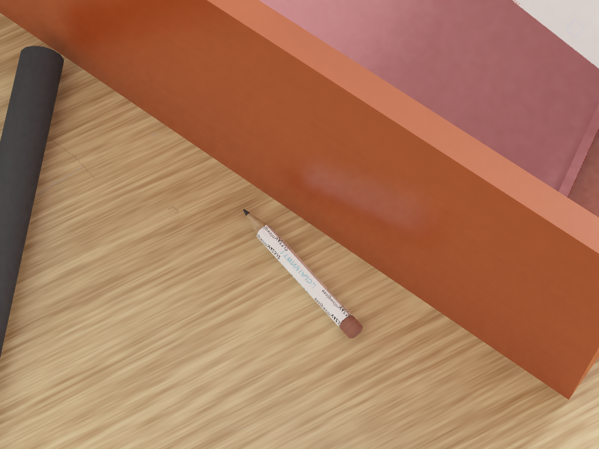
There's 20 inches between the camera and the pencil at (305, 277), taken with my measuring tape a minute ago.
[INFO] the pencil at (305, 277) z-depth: 20 inches
